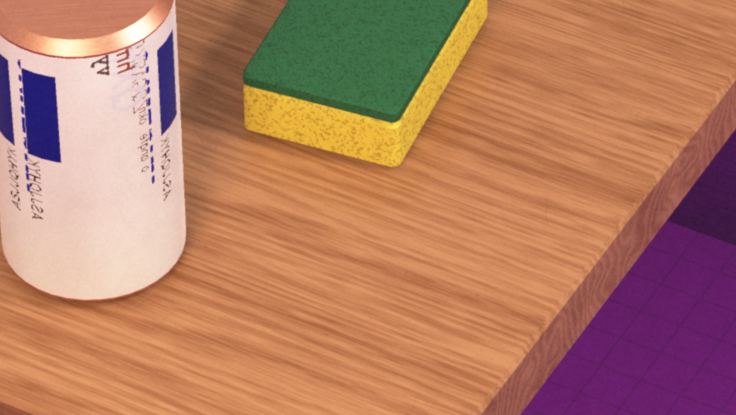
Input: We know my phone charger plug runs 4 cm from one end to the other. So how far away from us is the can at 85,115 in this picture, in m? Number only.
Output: 1.64
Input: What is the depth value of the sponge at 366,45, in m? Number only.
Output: 1.77
